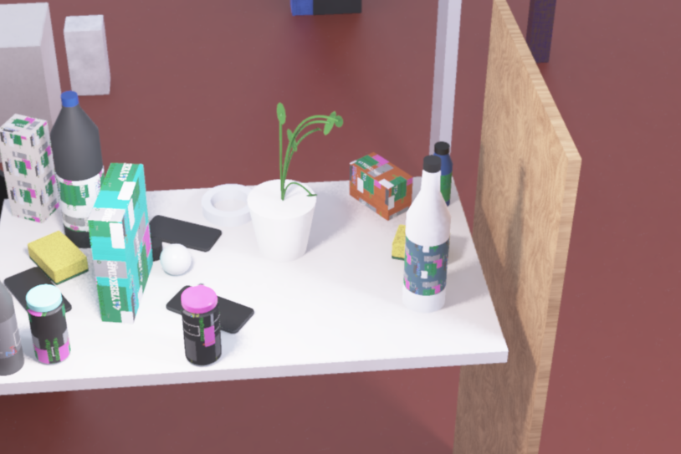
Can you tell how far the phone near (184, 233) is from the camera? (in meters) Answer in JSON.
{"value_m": 2.38}
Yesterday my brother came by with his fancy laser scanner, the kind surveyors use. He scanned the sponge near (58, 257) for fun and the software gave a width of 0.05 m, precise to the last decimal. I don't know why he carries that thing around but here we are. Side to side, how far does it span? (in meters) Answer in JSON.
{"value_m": 0.05}
